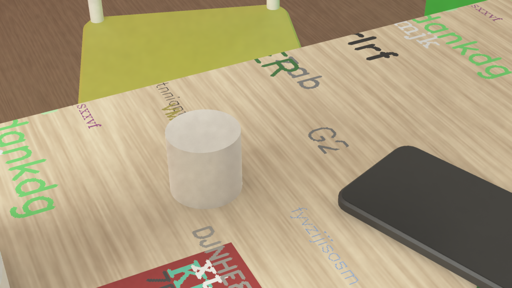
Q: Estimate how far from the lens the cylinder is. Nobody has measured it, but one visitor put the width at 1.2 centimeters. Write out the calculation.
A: Physical size ≈ 4.3 cm
Endpoints: (167, 162), (241, 156)
Size in pixels = √((241 − 167)² + (162 − 156)²) = 74 px
Focal length ≈ 800 px
Distance from the camera = focal length × physical size ÷ size in pixels = 800 × 4.3 ÷ 74 = 46.5 cm
